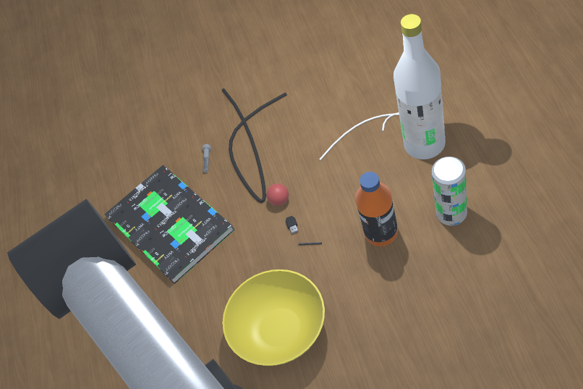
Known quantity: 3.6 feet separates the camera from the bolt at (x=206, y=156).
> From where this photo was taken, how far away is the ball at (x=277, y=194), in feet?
3.4 feet
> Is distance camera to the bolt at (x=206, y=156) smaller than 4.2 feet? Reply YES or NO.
YES
